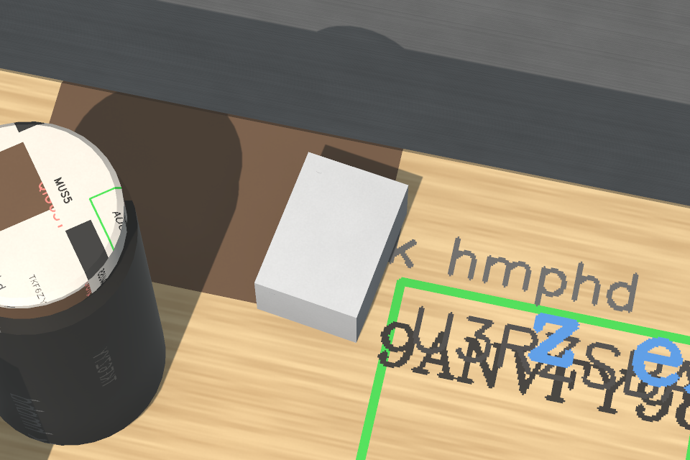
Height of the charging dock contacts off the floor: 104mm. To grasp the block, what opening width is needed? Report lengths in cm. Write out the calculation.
Distance from the camera ≈ 81.3 cm
Endpoints: (278, 225), (385, 267)
Apparent size = sqrt((385 - 278)^2 + (267 - 225)^2) = 115 px
Focal length ≈ 2170 px
Actual size = distance from the camera * apparent size / focal length = 81.3 * 115 / 2170 = 4.3 cm
